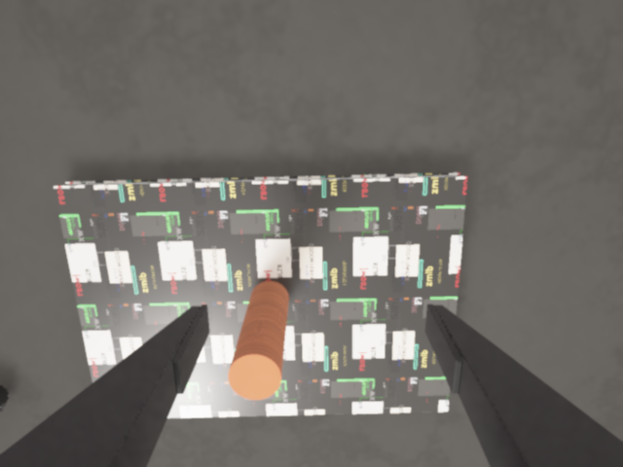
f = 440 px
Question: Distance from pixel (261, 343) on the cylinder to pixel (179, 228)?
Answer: The Euclidean distance from pixel (261, 343) on the cylinder to pixel (179, 228) measures 9.7 cm.

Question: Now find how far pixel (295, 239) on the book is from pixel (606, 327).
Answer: From pixel (295, 239) on the book to pixel (606, 327) it is 22.2 cm.

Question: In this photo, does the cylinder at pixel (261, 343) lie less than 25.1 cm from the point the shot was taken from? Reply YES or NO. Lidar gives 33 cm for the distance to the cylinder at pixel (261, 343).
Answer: NO.

